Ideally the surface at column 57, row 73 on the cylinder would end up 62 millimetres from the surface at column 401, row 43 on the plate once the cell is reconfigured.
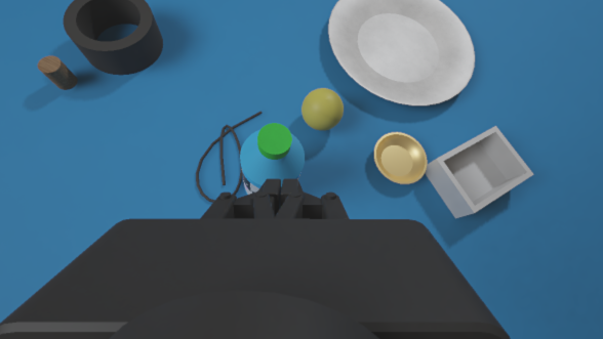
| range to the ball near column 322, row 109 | 377 millimetres |
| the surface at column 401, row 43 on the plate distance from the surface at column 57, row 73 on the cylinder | 492 millimetres |
